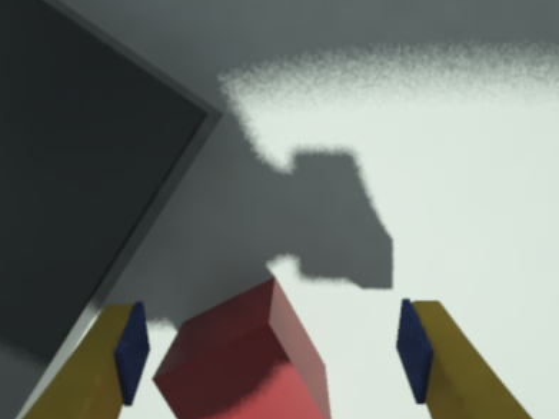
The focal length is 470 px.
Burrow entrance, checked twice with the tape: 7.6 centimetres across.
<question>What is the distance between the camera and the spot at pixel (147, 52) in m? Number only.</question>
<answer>0.127</answer>
